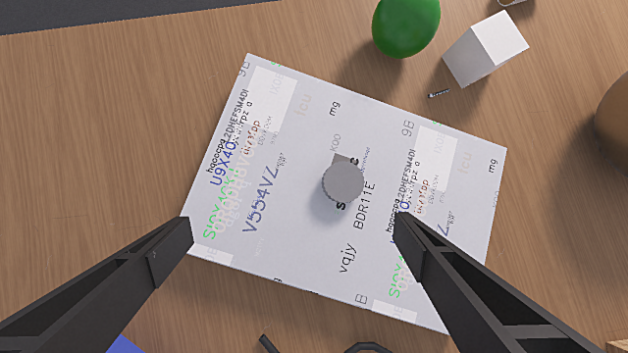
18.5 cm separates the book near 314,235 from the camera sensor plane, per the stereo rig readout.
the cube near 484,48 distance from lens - 20.3 cm
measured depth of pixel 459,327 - 6.3 cm
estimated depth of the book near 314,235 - 18.5 cm
